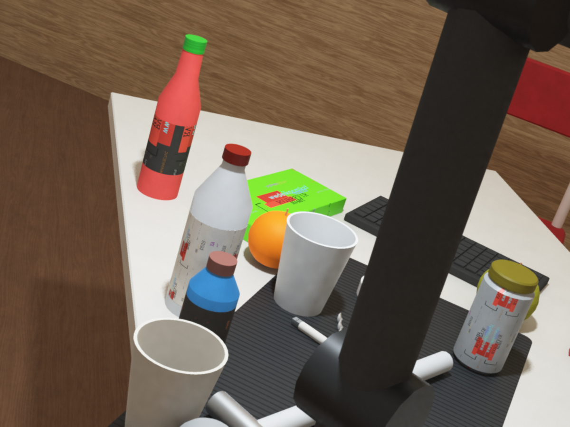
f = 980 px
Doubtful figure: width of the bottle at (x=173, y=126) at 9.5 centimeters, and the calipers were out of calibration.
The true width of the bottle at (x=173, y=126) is 5.9 centimeters.
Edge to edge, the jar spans 6.3 centimeters.
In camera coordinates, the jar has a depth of 115.7 centimeters.
